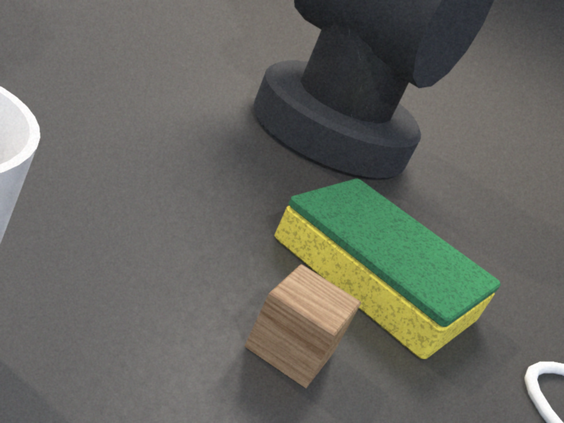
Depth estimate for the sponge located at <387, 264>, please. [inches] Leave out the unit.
14.3
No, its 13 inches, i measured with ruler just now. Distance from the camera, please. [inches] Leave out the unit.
13
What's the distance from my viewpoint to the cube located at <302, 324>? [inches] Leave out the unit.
10.6
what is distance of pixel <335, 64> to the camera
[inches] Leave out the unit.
17.9
